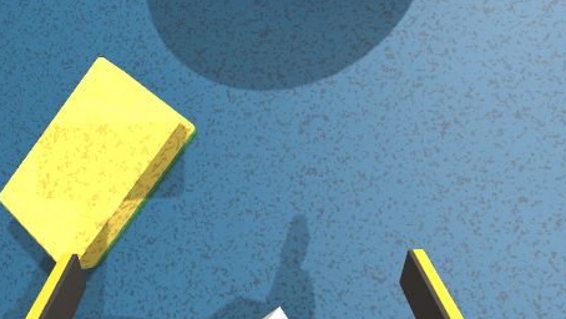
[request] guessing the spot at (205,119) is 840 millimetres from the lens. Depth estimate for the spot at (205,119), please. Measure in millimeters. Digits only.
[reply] 240
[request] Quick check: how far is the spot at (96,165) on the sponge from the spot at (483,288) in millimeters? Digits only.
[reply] 214
